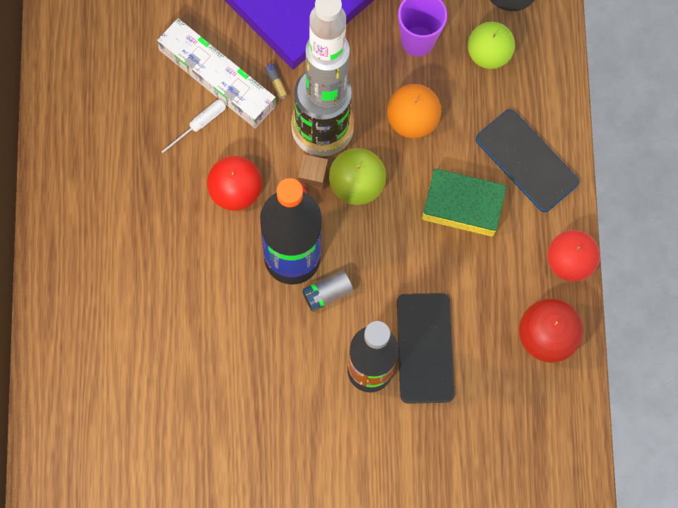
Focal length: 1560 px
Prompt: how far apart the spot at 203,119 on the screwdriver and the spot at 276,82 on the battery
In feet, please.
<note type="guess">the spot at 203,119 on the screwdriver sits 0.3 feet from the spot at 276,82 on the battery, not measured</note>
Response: It comes to 0.4 feet.

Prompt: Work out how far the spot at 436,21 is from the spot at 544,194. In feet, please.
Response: They're about 0.9 feet apart.

